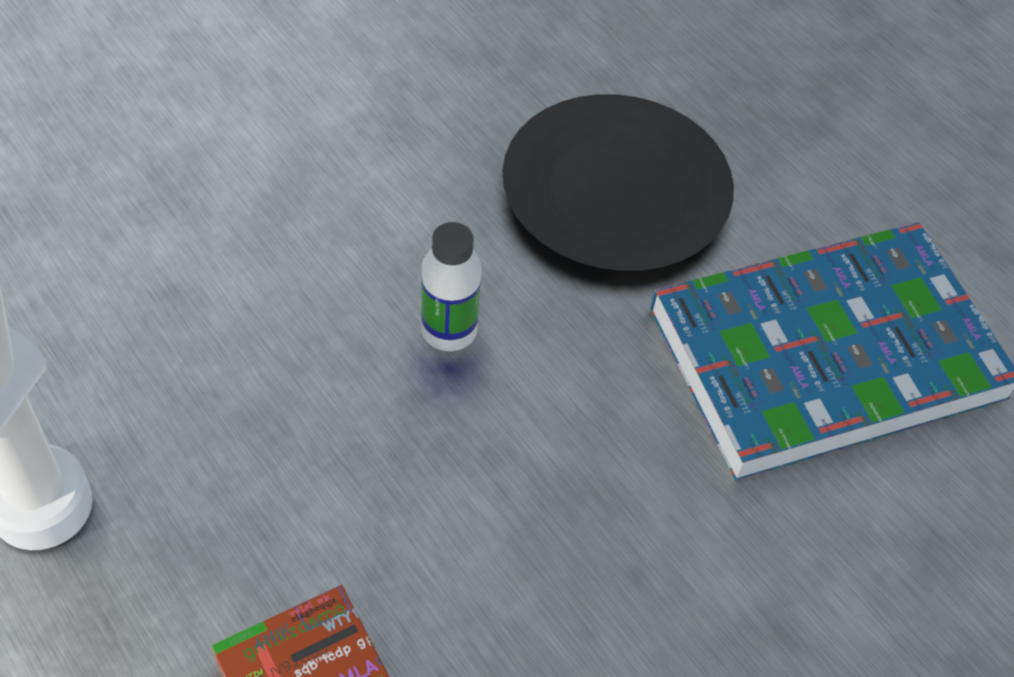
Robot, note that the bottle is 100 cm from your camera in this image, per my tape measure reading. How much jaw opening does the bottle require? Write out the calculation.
Distance: about 100.0 cm (as stated)
Edges: (421, 286), (479, 286)
Apparent span = 479 - 421 = 58 px
Focal length: about 1350 px
Real span = distance * apparent span / focal length = 100.0 * 58 / 1350 = 4.3 cm
